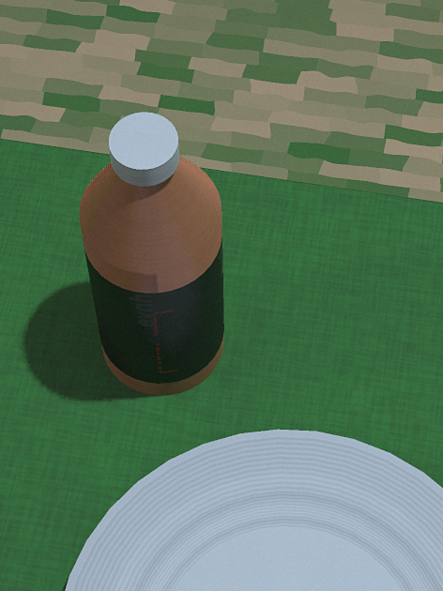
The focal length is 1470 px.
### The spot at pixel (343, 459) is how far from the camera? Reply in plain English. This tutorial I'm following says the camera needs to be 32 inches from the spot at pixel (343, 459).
The distance from the camera to the spot at pixel (343, 459) is 29.3 inches.

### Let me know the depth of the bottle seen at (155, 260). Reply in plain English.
The range from the camera to the bottle seen at (155, 260) is 26 inches.

